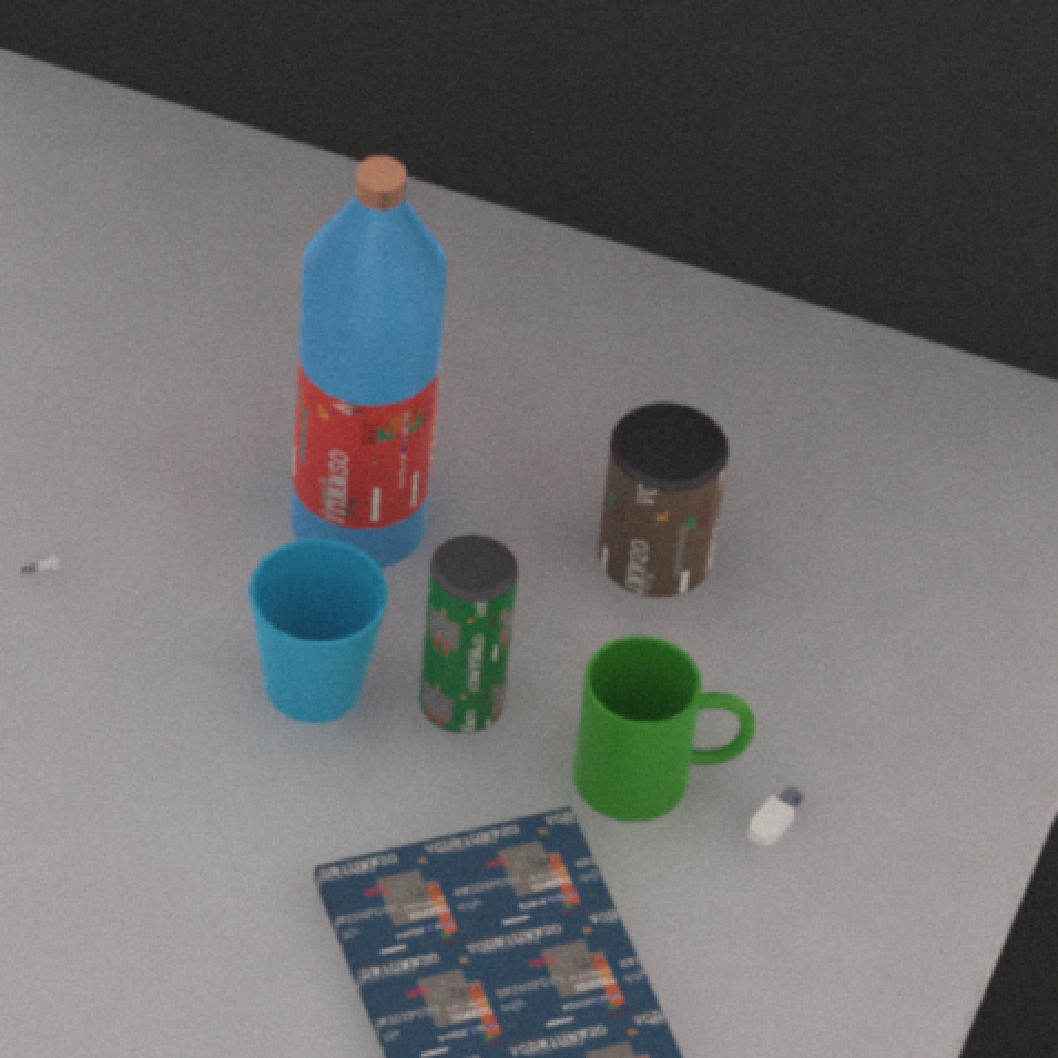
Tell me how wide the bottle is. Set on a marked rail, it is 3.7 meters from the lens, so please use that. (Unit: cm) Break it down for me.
Depth ≈ 370.0 cm (as stated)
Edges: (298, 355), (437, 365)
Span in the image = √((437 - 298)² + (365 - 355)²) = 139 px
Focal length ≈ 5120 px
True span = depth × span in the image / focal length = 370.0 × 139 / 5120 = 10.0 cm
